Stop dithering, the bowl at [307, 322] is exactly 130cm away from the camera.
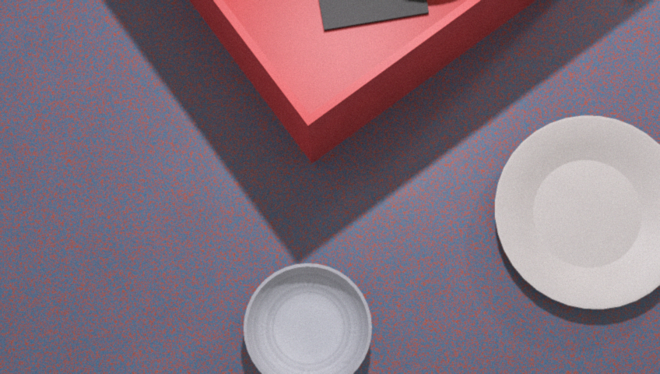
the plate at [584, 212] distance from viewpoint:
132.2cm
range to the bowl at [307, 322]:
130cm
